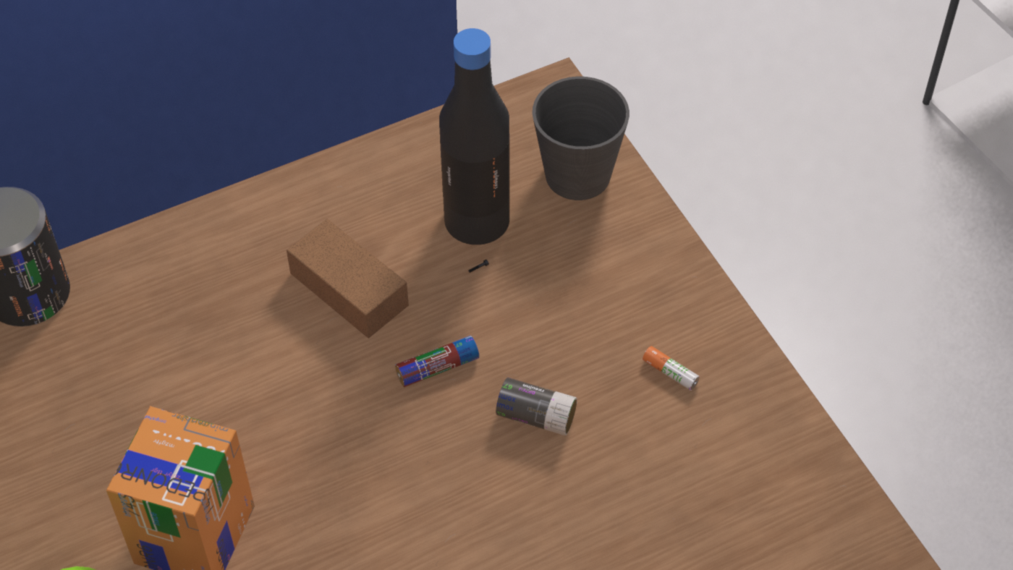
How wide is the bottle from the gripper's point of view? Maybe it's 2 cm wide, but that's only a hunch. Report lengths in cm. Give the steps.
Depth ≈ 148.5 cm
Endpoints: (440, 137), (509, 136)
Span in pixels = √((509 - 440)² + (137 - 136)²) = 69 px
Focal length ≈ 1760 px
True span = depth · span in pixels / focal length = 148.5 · 69 / 1760 = 5.8 cm
